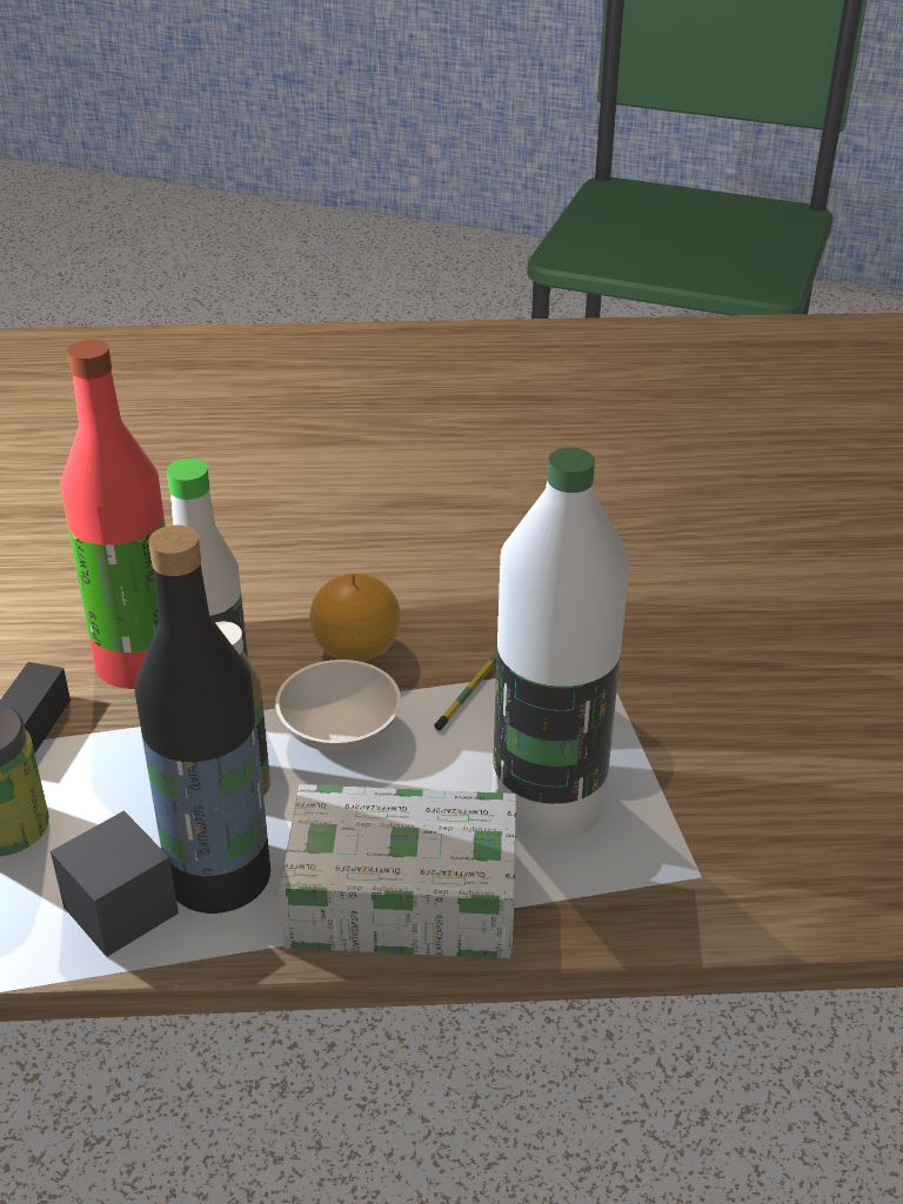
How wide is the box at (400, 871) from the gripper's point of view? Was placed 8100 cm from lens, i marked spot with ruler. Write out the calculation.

8100 cm can't be right, so I'll go by the picture.
Depth ≈ 98.0 cm
Endpoints: (283, 866), (514, 876)
Apparent size = √((514 − 283)² + (876 − 866)²) = 231 px
Focal length ≈ 1440 px
Actual size = depth × apparent size ÷ focal length = 98.0 × 231 ÷ 1440 = 15.7 cm
